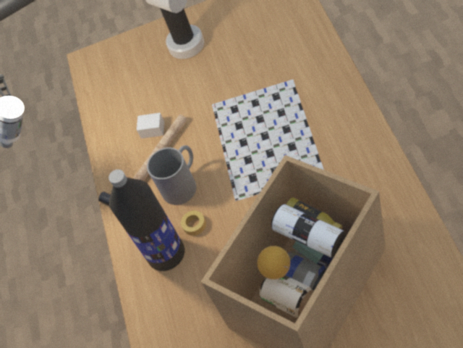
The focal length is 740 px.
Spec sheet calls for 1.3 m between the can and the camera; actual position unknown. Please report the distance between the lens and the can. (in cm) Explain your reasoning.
Physical size ≈ 13.6 cm
Opposite edges: (273, 214), (340, 245)
Size in the image = sqrt((340 - 273)^2 + (245 - 214)^2) = 74 px
Distance from the camera = focal length * physical size / size in the image = 740 * 13.6 / 74 = 136.0 cm
